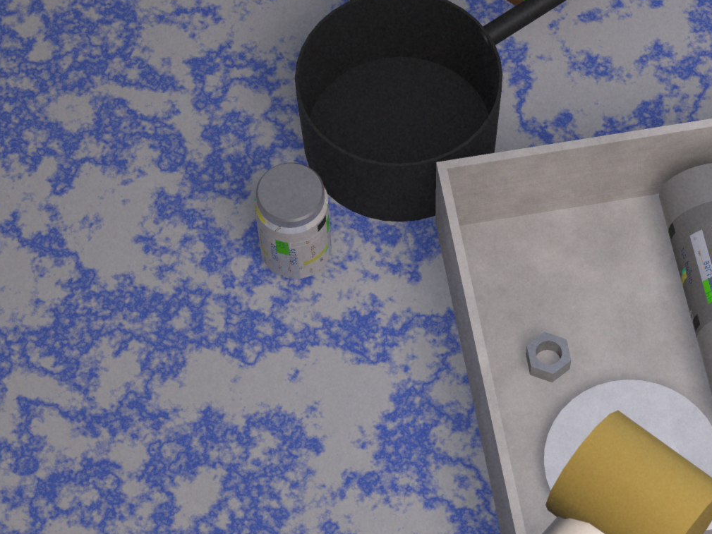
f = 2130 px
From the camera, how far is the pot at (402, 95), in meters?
2.17
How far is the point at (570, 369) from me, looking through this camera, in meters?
2.03
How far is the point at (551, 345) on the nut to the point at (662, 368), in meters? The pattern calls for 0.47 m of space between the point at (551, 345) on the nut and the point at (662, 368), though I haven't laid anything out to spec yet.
0.11
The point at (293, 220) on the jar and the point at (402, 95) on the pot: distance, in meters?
0.26
